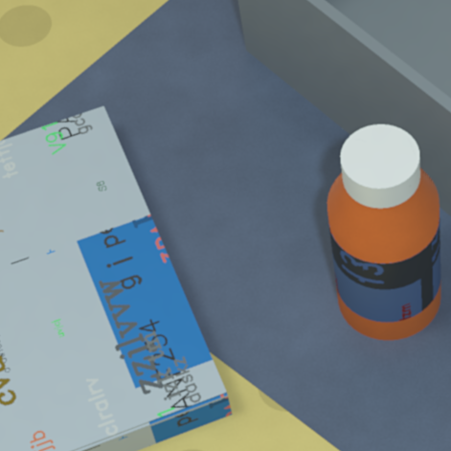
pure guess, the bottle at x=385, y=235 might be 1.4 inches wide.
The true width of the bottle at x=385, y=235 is 1.7 inches.
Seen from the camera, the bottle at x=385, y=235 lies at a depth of 27.3 inches.
